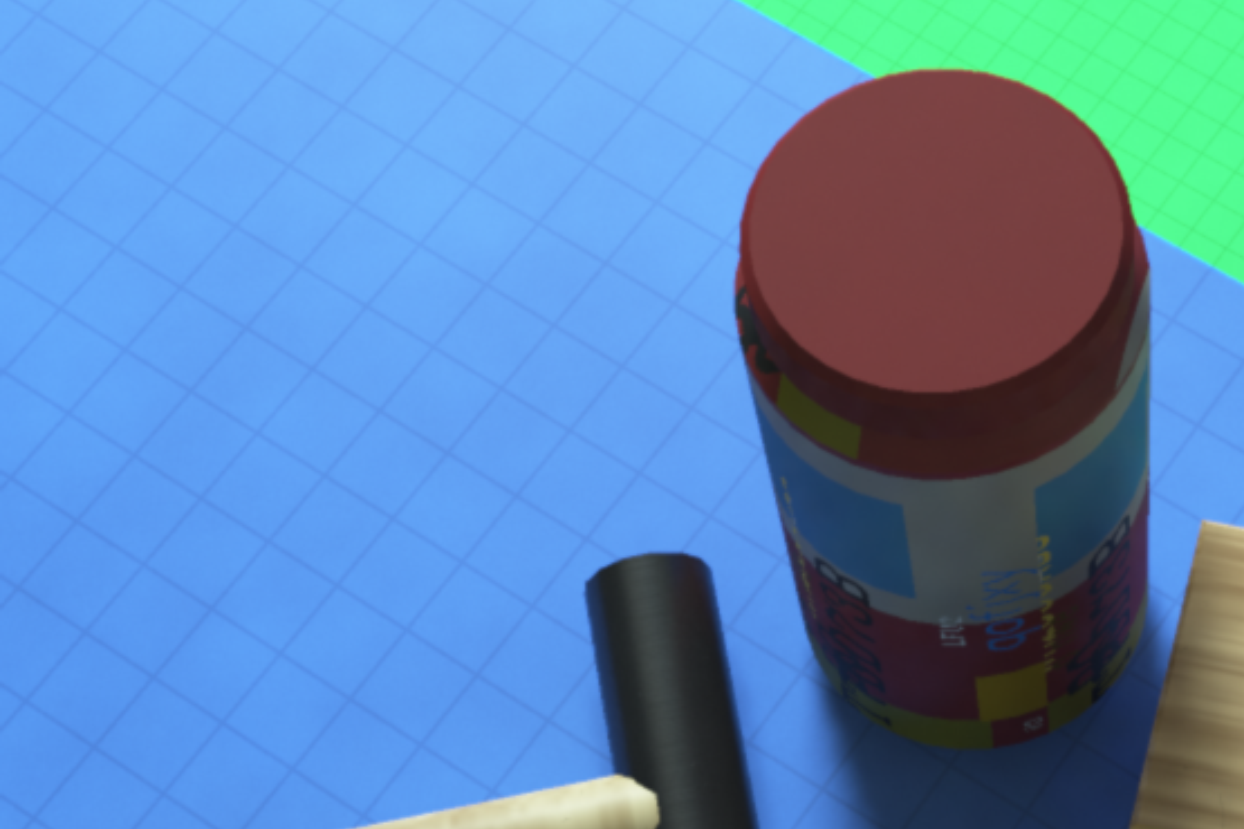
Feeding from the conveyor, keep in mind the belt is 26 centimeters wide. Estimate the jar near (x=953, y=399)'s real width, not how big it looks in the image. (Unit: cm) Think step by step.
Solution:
Distance ≈ 56.6 cm
Opposite edges: (756, 408), (1148, 408)
Size in the image = 1148 - 756 = 392 px
Focal length ≈ 3220 px
Real size = distance × size in the image / focal length = 56.6 × 392 / 3220 = 6.9 cm
